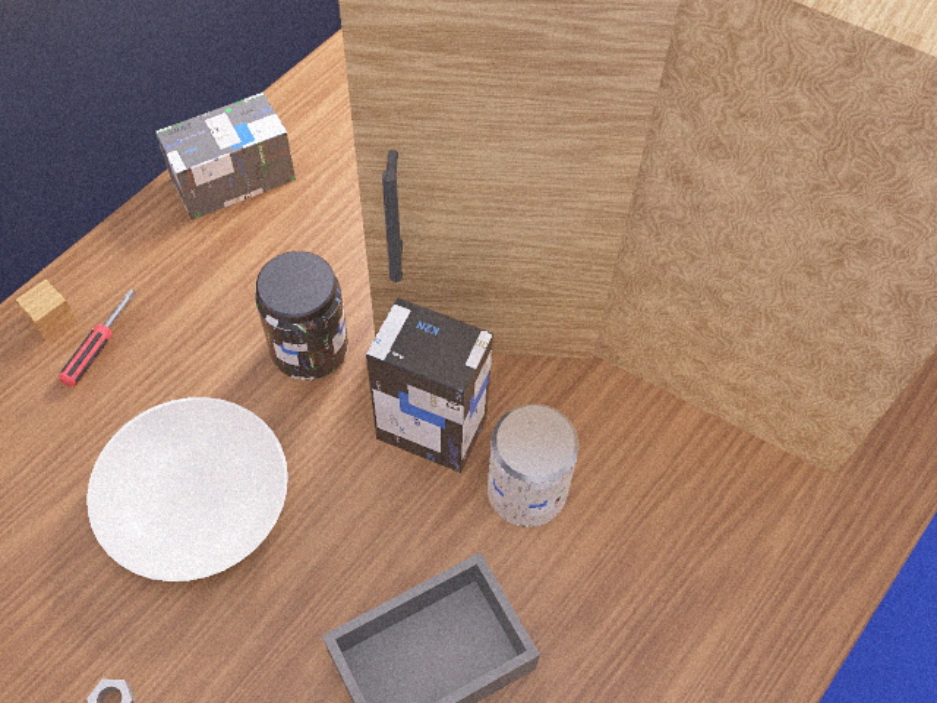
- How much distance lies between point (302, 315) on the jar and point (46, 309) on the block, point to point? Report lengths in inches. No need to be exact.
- They're about 11 in apart.
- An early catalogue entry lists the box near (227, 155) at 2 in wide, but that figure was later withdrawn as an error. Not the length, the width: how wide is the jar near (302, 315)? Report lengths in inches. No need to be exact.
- Looks like 3 in.
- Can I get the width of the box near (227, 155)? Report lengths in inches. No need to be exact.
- Looks like 5 in.
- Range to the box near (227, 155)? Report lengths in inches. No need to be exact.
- I'd estimate 43 in.
